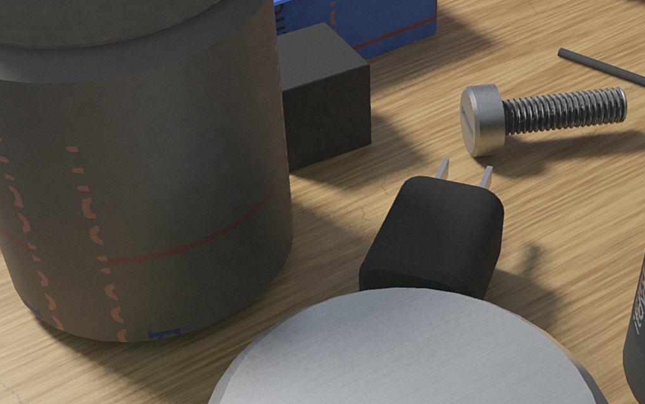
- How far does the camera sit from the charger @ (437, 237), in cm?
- The depth is 24.2cm.
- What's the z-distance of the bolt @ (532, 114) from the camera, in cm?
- It's 30.6cm away.
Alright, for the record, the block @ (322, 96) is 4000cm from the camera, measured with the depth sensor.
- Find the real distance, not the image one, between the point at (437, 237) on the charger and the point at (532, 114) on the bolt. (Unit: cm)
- Estimated: 8.3cm.
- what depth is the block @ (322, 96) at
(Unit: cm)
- I think there's been a mix-up: it looks like 30.1cm, not 4000cm.
